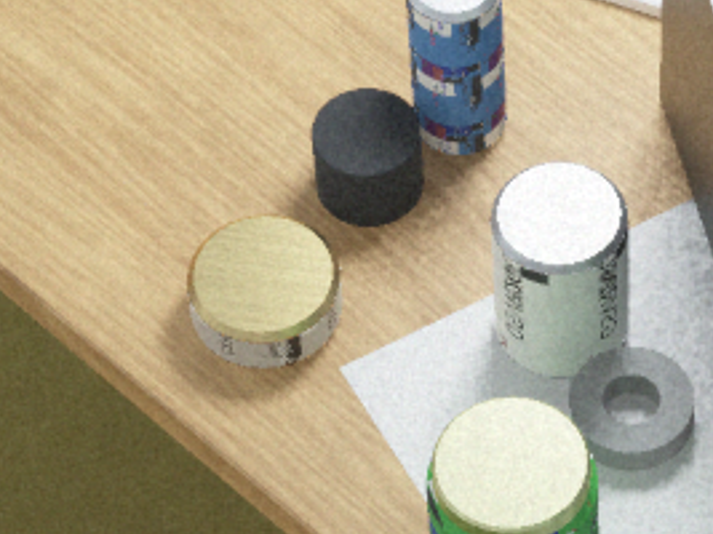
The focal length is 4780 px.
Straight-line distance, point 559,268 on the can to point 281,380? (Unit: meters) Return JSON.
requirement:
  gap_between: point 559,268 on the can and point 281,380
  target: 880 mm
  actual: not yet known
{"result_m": 0.19}

